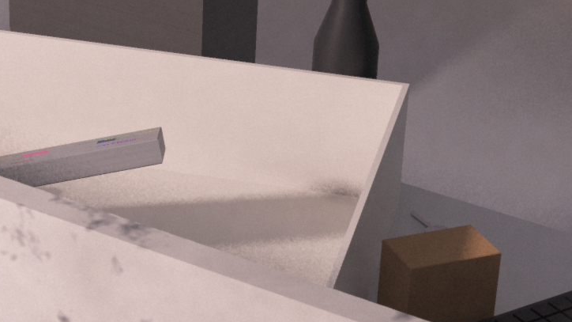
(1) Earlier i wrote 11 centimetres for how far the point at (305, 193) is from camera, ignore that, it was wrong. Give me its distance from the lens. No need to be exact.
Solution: 161 centimetres.
